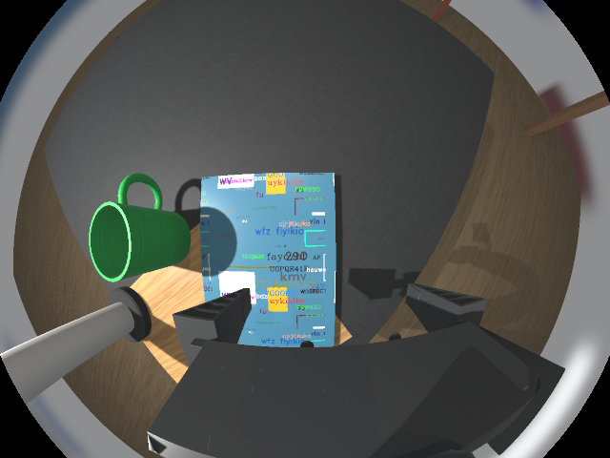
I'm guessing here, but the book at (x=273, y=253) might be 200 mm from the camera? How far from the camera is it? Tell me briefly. Depth: 225 mm.
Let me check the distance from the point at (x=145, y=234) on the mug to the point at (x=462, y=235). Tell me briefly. The distance is about 1627 mm.
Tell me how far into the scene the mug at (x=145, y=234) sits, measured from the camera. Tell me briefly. About 144 mm.
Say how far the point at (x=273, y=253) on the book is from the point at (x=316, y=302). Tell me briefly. Around 76 mm.
